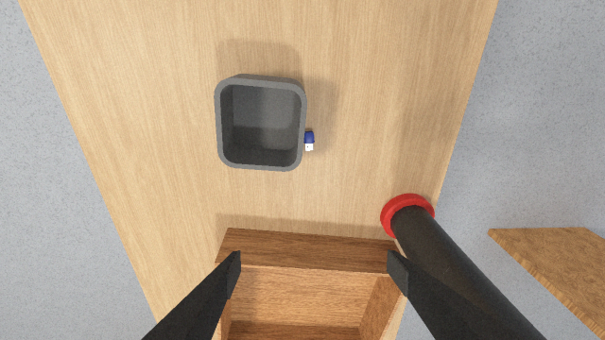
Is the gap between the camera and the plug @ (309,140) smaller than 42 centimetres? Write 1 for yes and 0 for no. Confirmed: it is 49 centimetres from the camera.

0

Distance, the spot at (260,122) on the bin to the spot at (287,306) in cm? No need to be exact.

58 centimetres

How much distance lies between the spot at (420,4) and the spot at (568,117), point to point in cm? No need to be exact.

174 centimetres

